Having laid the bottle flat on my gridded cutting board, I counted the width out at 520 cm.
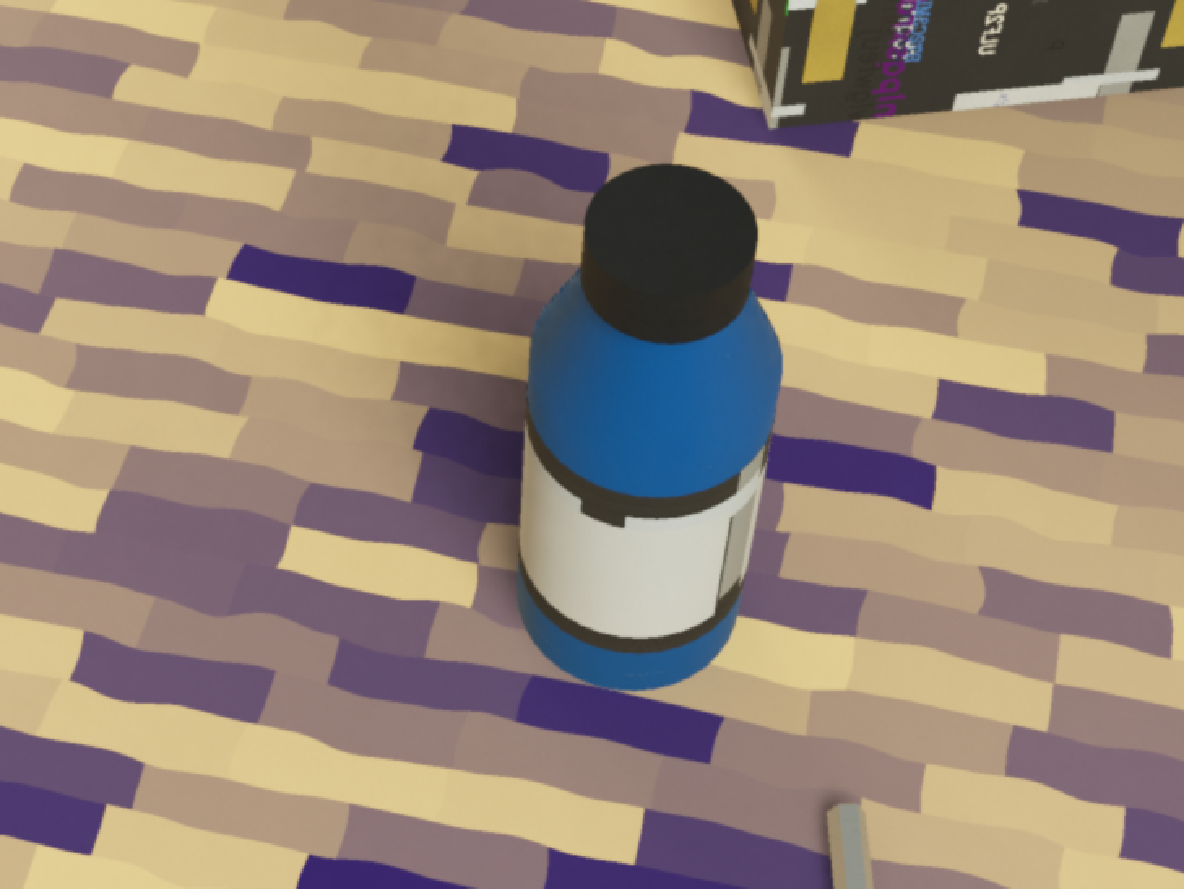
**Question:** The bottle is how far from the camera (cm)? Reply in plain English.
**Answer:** Close to 44.1 cm.

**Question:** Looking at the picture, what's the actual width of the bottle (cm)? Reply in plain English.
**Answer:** 520 cm can't be right. It looks like about 4.4 cm.

